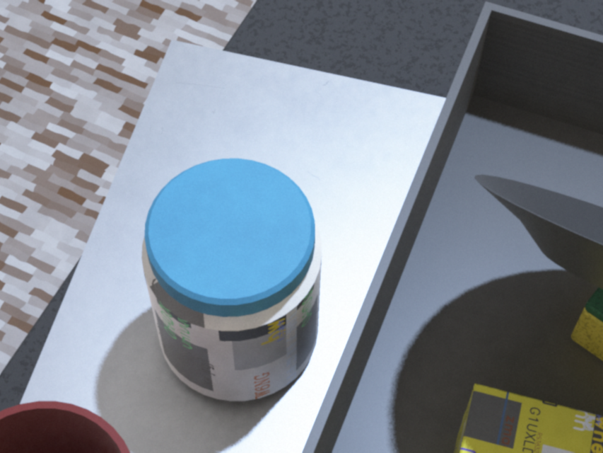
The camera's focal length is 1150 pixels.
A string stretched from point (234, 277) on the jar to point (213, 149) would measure 17 centimetres.
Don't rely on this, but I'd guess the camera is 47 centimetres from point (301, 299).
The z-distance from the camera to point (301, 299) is 50 centimetres.
